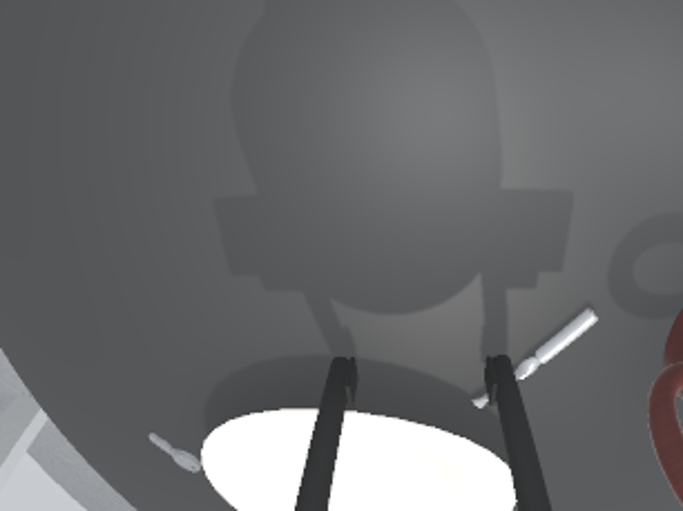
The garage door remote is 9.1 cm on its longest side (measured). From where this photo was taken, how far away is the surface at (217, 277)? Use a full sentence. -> The surface at (217, 277) has a depth from the camera of 13 cm.
